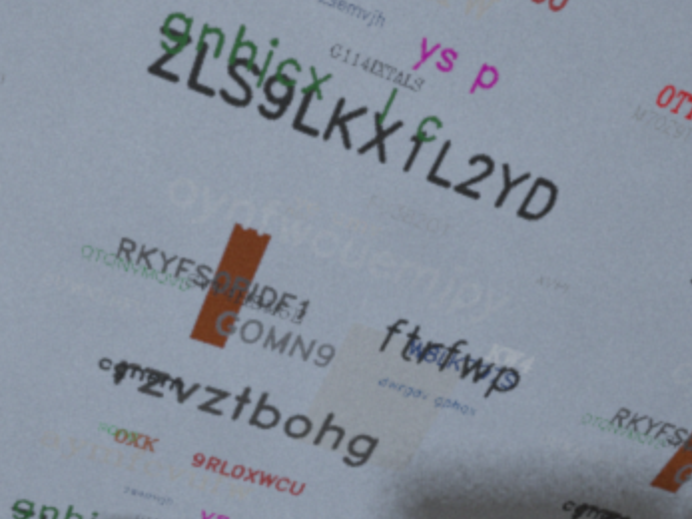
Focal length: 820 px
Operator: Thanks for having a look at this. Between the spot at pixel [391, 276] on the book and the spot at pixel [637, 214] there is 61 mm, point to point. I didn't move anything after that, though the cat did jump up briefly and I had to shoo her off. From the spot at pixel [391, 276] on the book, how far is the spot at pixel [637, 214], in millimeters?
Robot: 61 mm
